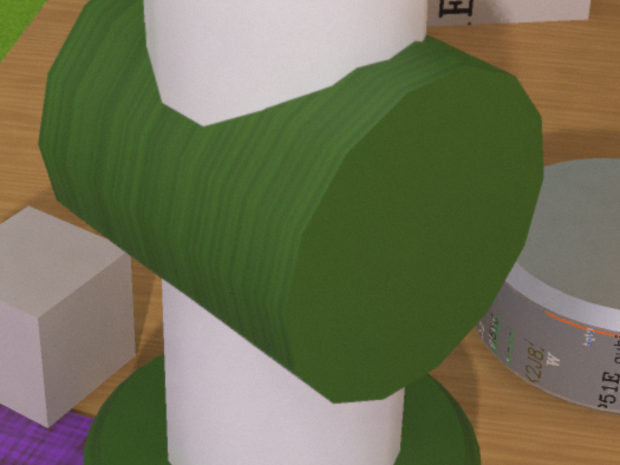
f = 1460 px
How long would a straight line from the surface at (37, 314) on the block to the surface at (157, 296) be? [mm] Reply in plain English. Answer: The segment joining the surface at (37, 314) on the block and the surface at (157, 296) has a length of 75mm.
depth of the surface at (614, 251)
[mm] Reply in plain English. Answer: The surface at (614, 251) has a depth from the camera of 404mm.
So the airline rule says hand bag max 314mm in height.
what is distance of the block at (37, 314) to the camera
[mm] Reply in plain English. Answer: The block at (37, 314) has a depth from the camera of 369mm.
